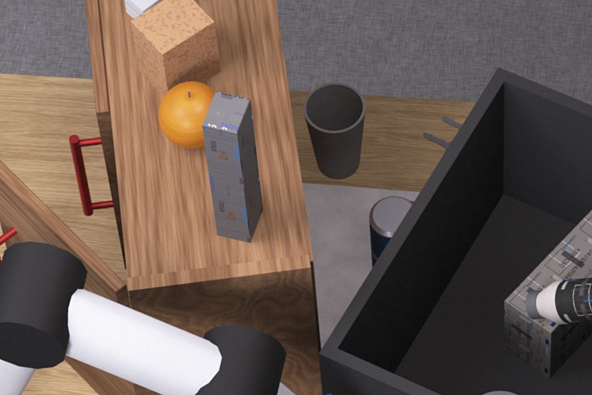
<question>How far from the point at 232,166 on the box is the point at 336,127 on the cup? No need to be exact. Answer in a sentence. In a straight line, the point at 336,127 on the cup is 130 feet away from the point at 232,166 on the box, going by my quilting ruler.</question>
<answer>Roughly 2 feet. The 130 feet figure must have the wrong number or unit.</answer>
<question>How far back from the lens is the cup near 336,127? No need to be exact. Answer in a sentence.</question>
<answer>I'd estimate 11 feet.</answer>
